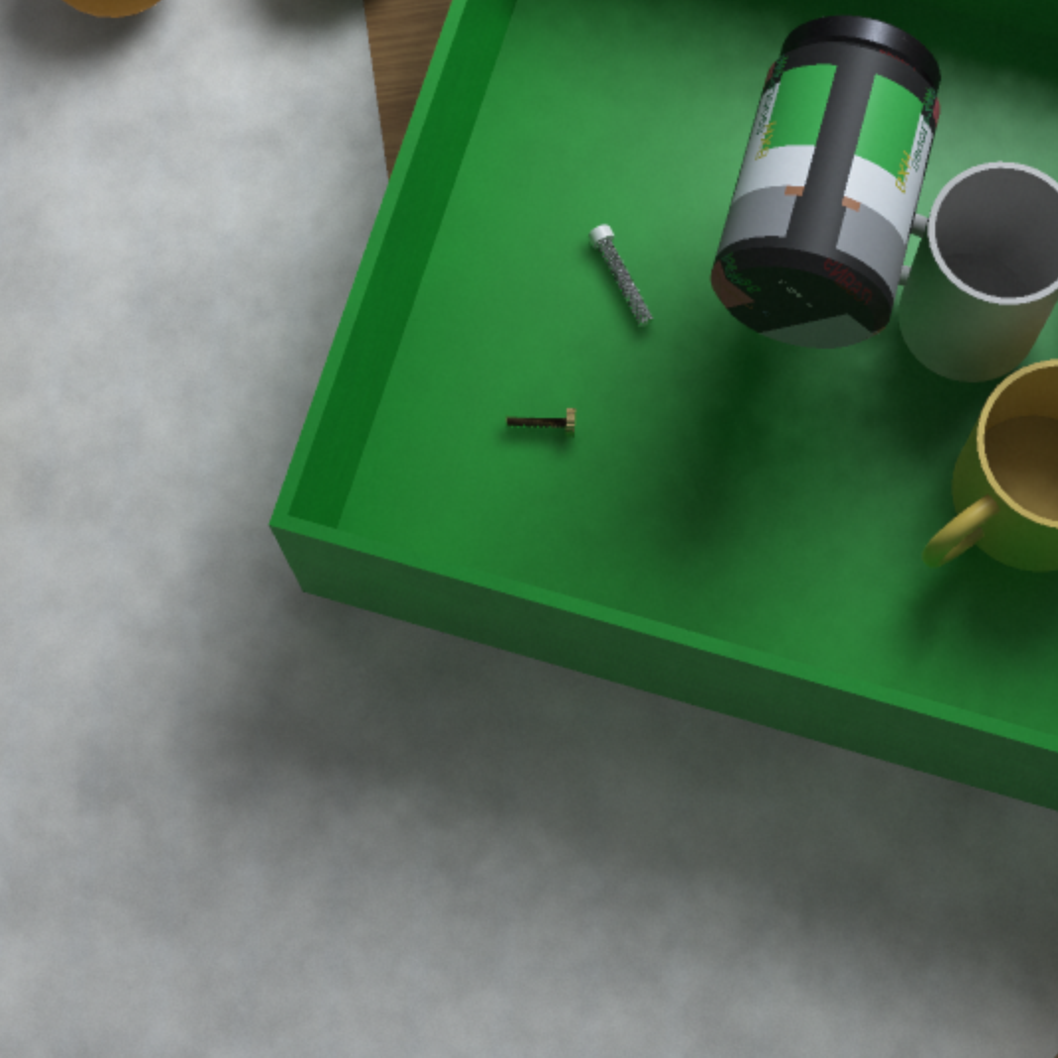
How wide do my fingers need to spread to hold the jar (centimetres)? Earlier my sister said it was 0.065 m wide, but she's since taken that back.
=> 7.9 cm.
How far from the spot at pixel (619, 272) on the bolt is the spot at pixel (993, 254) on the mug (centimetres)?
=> 18.9 cm.
